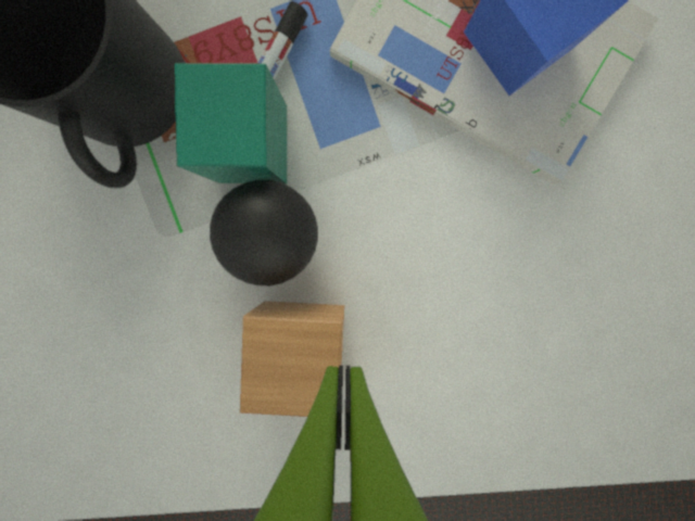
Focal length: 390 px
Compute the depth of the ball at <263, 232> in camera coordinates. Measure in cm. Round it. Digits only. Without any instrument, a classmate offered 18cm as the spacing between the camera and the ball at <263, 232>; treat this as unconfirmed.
22

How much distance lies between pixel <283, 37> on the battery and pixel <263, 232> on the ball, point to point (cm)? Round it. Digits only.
14

